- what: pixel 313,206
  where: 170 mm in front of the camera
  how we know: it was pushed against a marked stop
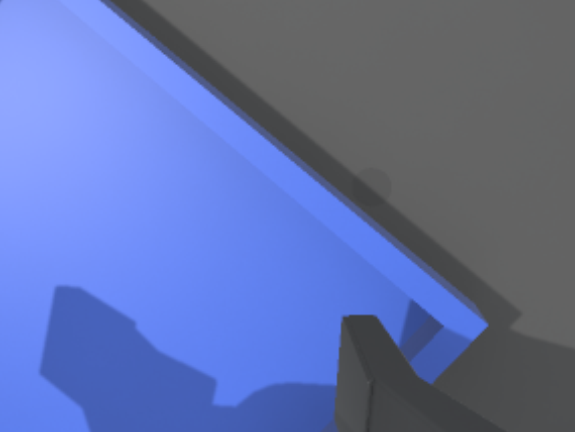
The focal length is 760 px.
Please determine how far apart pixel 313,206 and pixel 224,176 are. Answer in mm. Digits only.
27

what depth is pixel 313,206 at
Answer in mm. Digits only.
170

